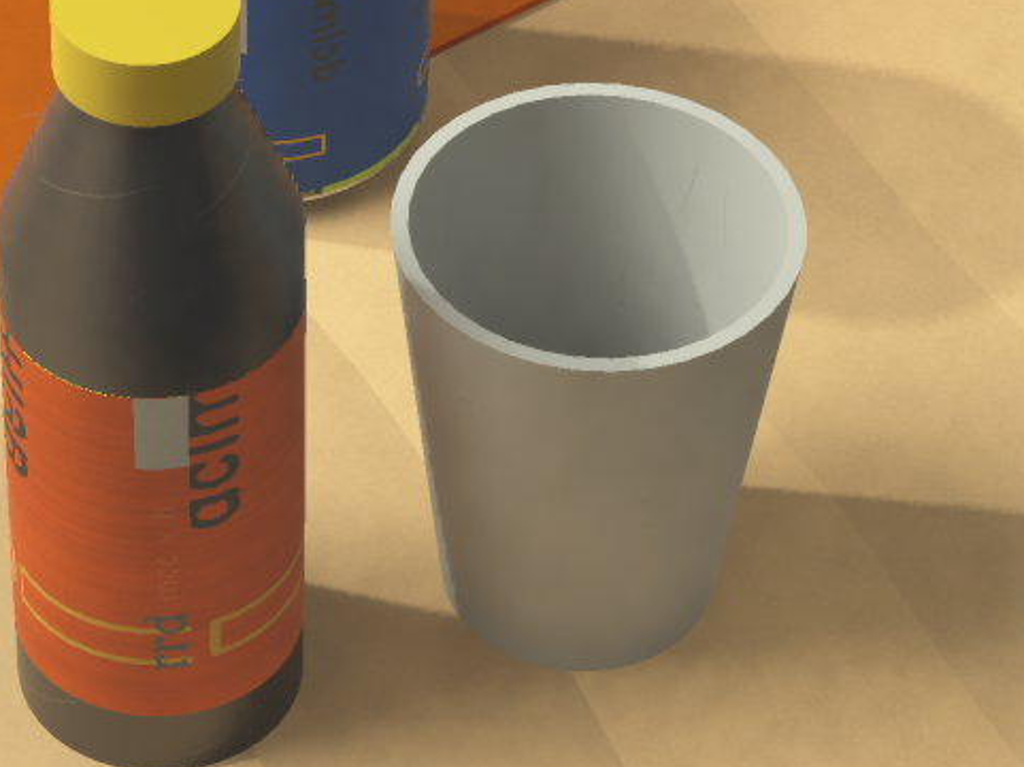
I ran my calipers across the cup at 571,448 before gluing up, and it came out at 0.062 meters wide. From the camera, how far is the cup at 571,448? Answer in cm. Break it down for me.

Actual span ≈ 6.2 cm (as stated)
Opposite edges: (404, 325), (755, 421)
Apparent span = √((755 - 404)² + (421 - 325)²) = 364 px
Focal length ≈ 5240 px
Depth = focal length · actual span / apparent span = 5240 · 6.2 / 364 = 89.3 cm
